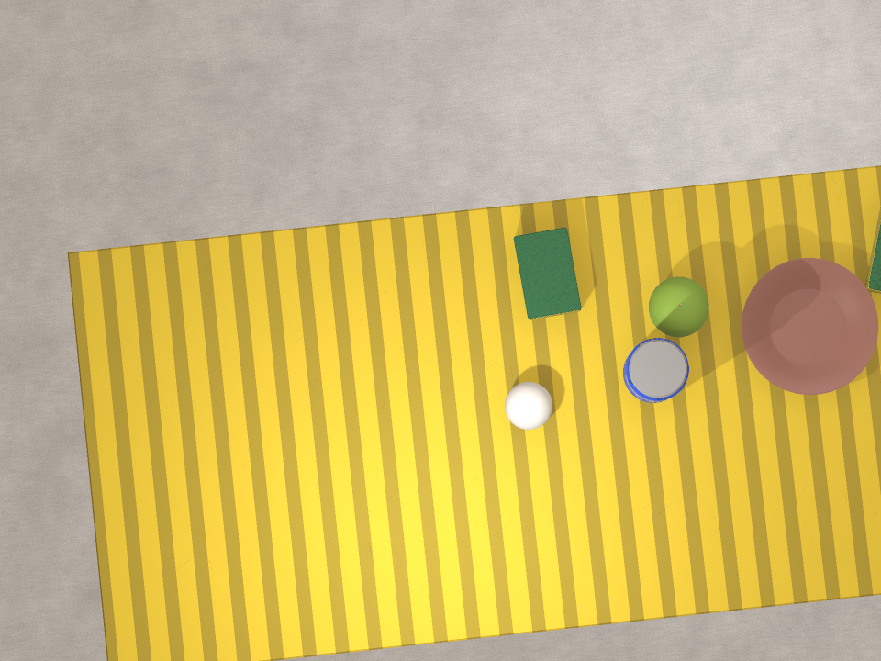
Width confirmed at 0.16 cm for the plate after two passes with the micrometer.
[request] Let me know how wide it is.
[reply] 0.16 cm can't be right. It looks like about 0.16 meters.
